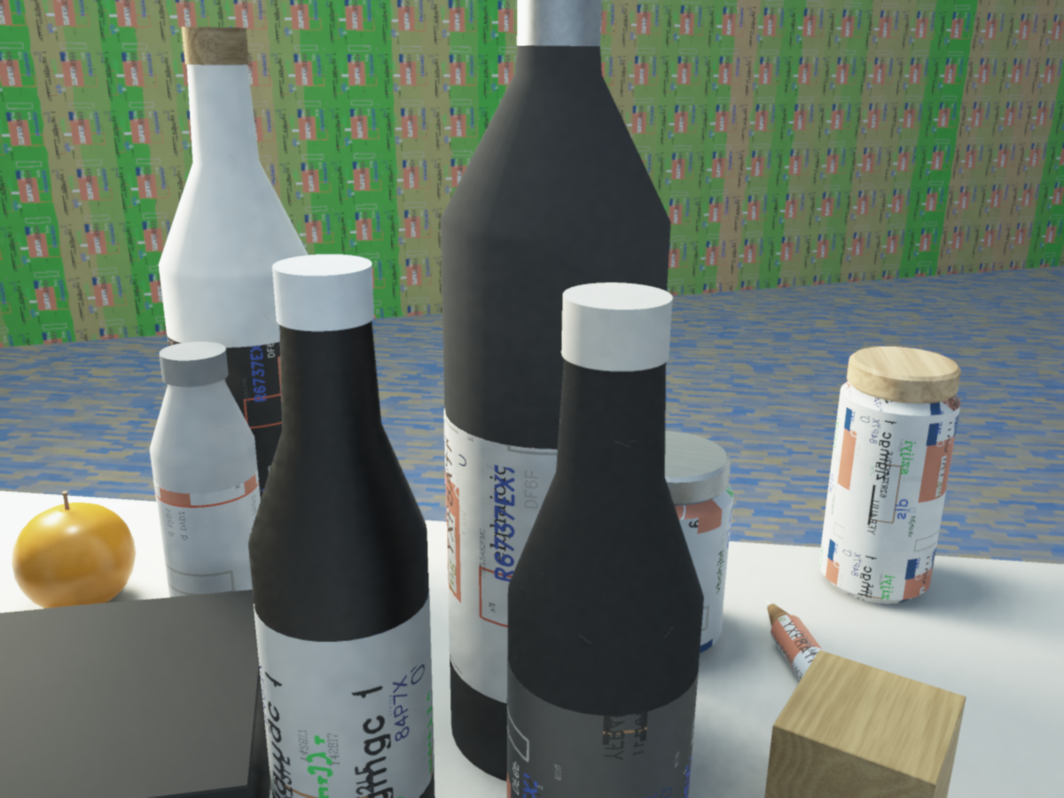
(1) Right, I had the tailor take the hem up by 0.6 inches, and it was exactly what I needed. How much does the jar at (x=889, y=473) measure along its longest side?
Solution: 5.6 inches
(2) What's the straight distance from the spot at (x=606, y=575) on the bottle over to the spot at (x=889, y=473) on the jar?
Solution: 11.9 inches
